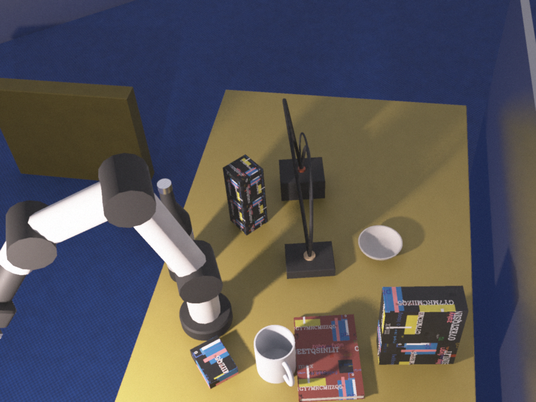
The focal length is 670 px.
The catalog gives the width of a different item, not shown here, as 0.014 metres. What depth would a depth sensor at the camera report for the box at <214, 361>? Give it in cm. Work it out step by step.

Real size ~ 6.9 cm
Edge pixels: (199, 369), (228, 353)
Size in pixels = sqrt((228 - 199)**2 + (369 - 353)**2) = 33 px
Depth = focal length * real size / size in pixels = 670 * 6.9 / 33 = 140.1 cm
